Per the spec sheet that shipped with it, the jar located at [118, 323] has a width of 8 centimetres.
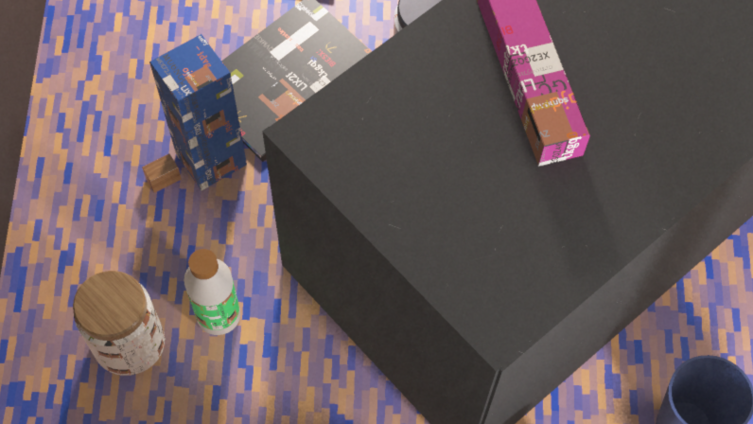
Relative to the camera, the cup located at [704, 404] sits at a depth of 127.7 centimetres.
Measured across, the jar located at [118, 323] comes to 8 centimetres.
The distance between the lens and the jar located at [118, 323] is 120.2 centimetres.
